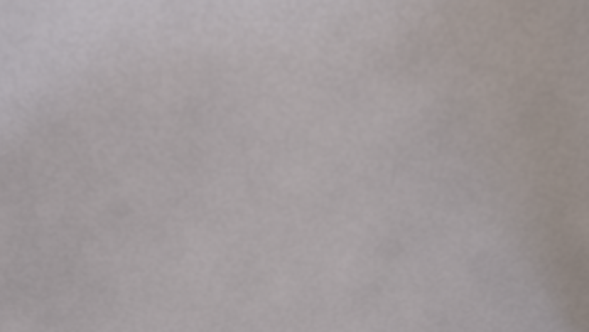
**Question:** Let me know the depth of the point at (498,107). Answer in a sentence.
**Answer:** Seen from the camera, the point at (498,107) lies at a depth of 10.8 cm.

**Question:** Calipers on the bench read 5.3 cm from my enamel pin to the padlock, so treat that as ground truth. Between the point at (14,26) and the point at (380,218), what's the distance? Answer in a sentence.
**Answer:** The straight-line distance between the point at (14,26) and the point at (380,218) is 5.6 cm.

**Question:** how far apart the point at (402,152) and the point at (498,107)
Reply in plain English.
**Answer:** Straight-line distance, the point at (402,152) to the point at (498,107): 1.4 cm.

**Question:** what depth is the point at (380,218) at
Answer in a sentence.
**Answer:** The point at (380,218) is at a depth of 11.5 cm.

